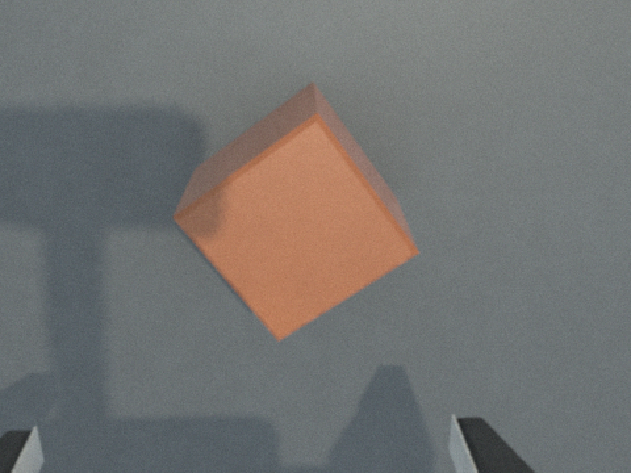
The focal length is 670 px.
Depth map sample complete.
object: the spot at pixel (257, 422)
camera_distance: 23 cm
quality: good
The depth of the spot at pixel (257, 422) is 23 cm.
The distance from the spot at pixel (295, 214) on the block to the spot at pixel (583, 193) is 9.5 cm.
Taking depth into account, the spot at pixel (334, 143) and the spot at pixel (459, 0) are 6.1 cm apart.
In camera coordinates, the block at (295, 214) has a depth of 15.5 cm.
